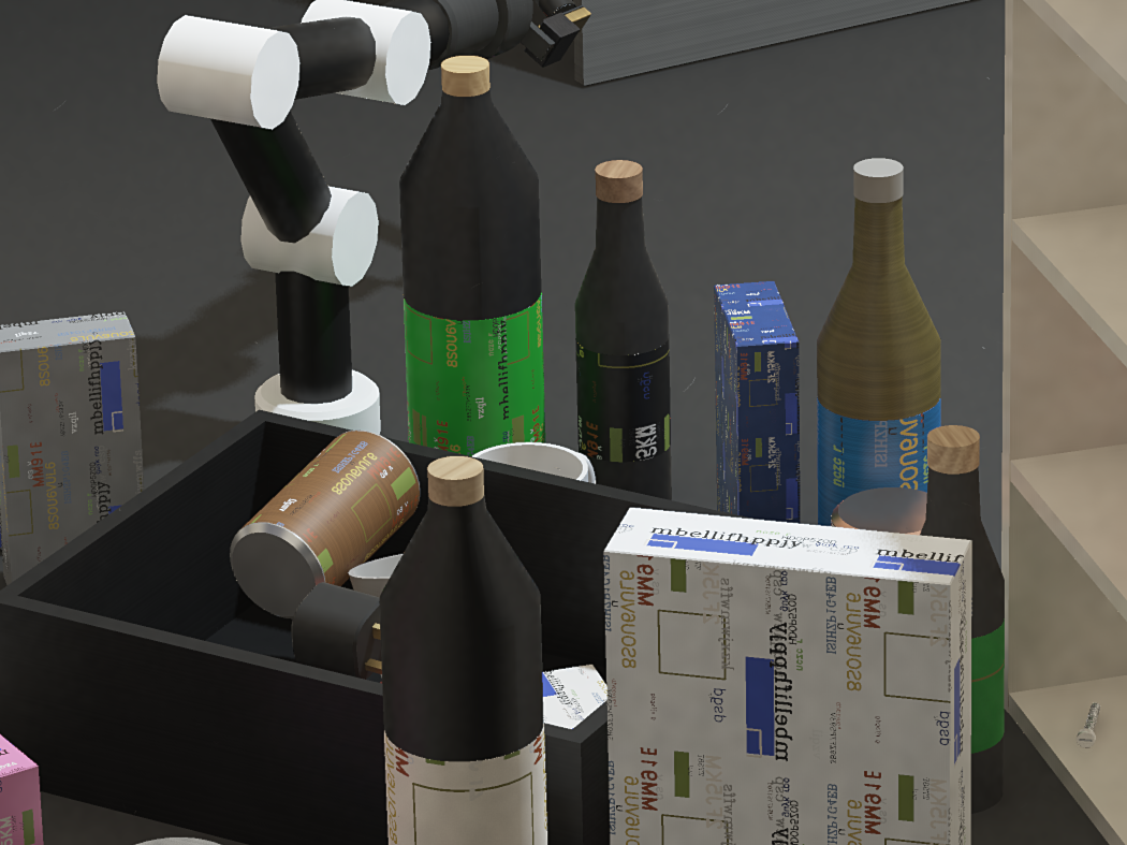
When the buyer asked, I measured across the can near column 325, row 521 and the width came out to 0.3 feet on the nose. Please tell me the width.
0.3 feet

